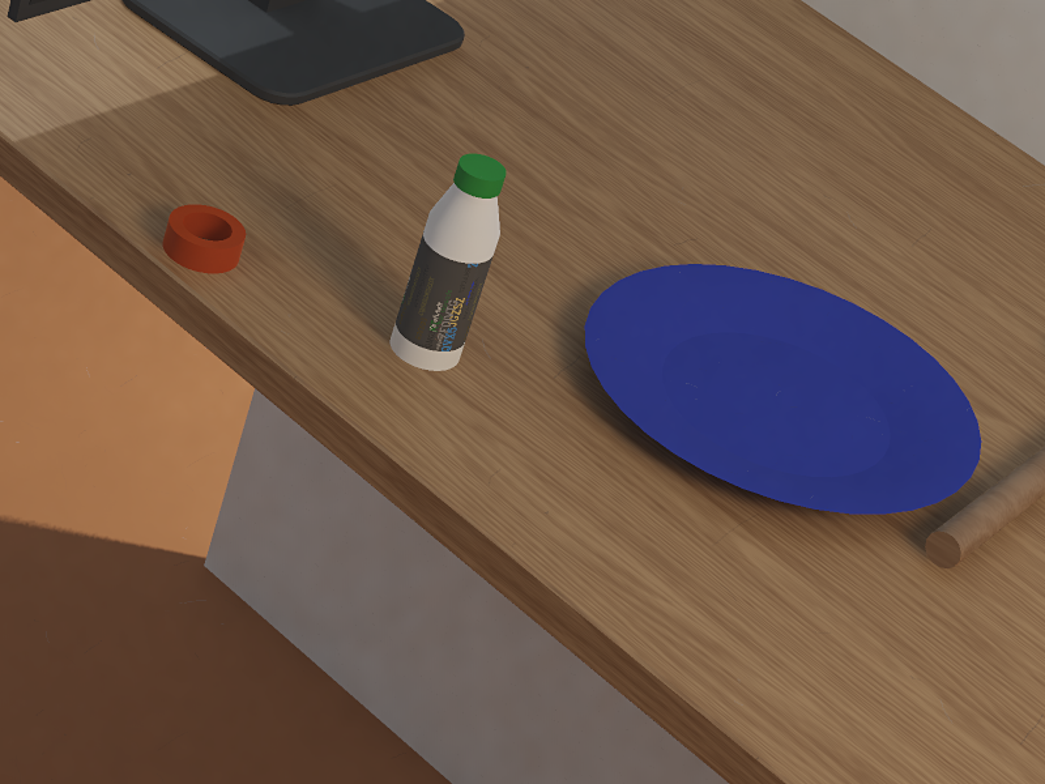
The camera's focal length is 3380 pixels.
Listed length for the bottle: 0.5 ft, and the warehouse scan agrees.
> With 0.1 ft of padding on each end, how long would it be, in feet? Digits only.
0.7
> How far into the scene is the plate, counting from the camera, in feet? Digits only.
7.7
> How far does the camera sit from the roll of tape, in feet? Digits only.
7.4
